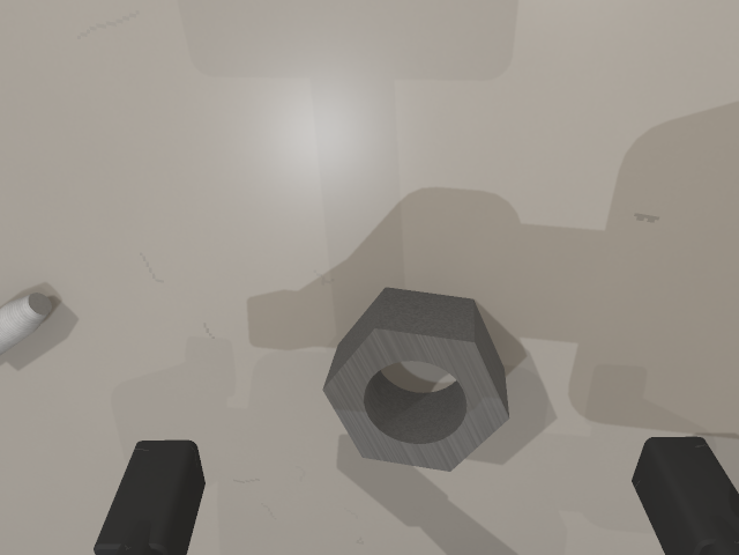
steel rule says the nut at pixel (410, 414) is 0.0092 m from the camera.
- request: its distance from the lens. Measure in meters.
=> About 0.132 m, going by the photo. Is 0.0092 m a typo?
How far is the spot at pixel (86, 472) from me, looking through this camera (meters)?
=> Somewhere near 0.166 m.
